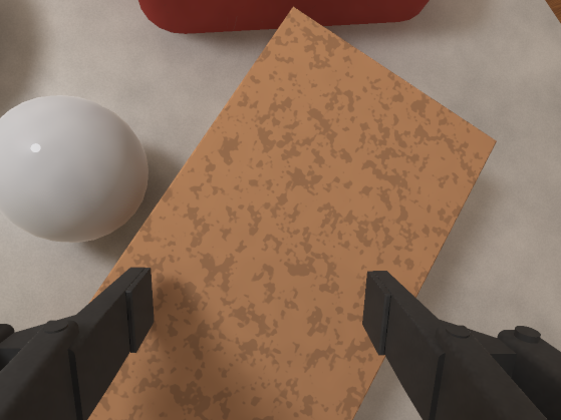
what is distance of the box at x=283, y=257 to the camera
13.3 centimetres

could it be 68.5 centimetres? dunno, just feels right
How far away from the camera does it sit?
13.3 centimetres

